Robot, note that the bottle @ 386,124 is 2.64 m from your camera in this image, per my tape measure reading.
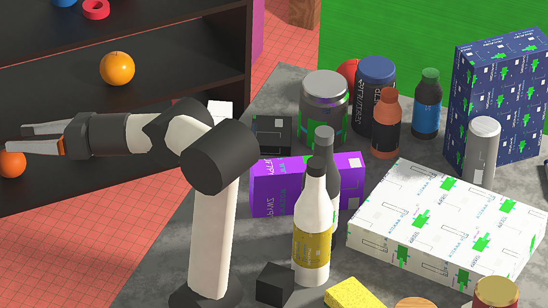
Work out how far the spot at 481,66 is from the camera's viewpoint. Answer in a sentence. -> The camera sees the spot at 481,66 at a depth of 2.53 m.
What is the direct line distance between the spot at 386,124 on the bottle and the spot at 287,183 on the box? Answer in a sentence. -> Between the spot at 386,124 on the bottle and the spot at 287,183 on the box, the distance is 0.2 m.
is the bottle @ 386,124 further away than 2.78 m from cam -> No
